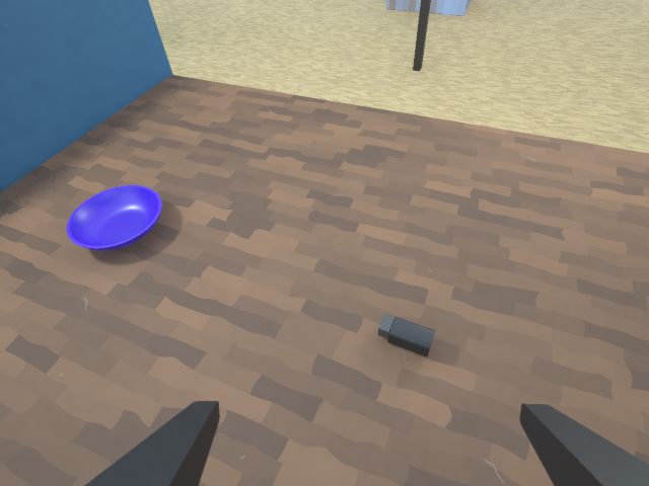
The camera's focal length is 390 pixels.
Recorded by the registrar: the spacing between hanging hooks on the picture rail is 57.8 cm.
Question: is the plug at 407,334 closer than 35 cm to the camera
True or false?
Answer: true

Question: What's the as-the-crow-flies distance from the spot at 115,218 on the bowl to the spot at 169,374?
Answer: 20.7 cm

